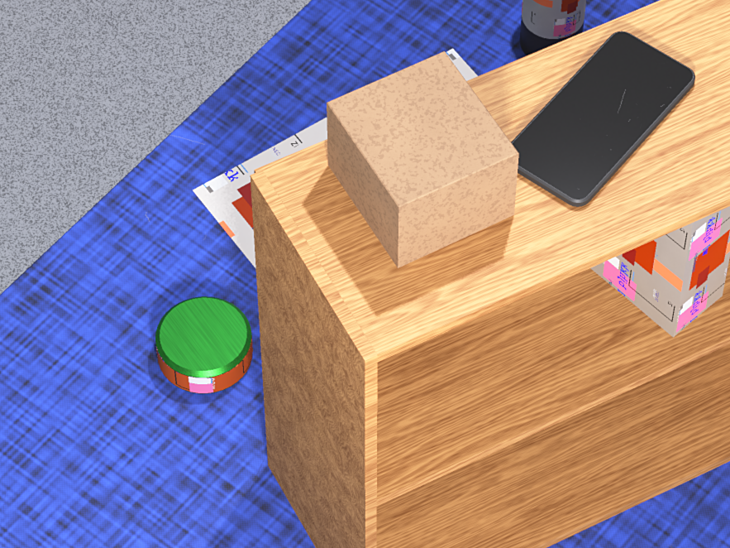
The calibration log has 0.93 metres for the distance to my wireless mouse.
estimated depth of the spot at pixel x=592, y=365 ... 2.15 metres
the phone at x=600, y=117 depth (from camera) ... 2.02 metres
